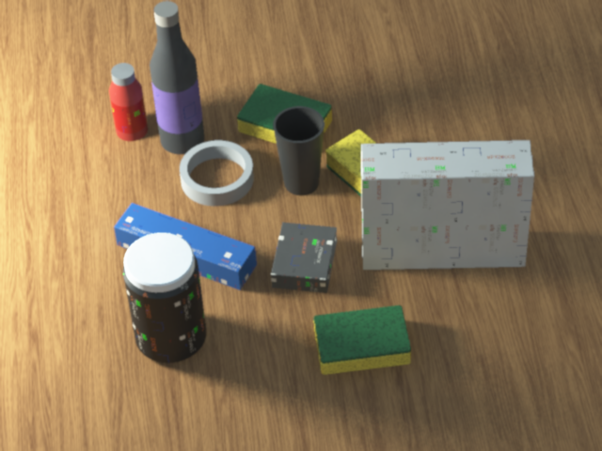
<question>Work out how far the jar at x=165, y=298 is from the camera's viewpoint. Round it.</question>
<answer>1.9 metres</answer>
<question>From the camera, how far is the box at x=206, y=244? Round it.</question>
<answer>2.1 metres</answer>
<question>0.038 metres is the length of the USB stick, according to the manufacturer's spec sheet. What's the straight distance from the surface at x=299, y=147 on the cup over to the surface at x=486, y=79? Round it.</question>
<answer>0.3 metres</answer>
